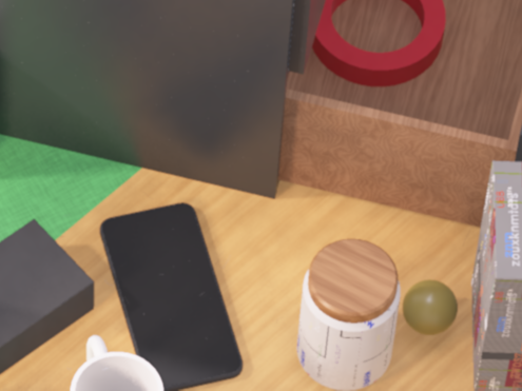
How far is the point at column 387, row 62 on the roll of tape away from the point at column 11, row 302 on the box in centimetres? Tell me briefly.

~38cm

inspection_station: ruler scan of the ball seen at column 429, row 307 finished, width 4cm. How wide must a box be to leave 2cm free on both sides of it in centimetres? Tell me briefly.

That comes to 8cm.

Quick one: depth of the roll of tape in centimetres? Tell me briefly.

Depth: 282cm.

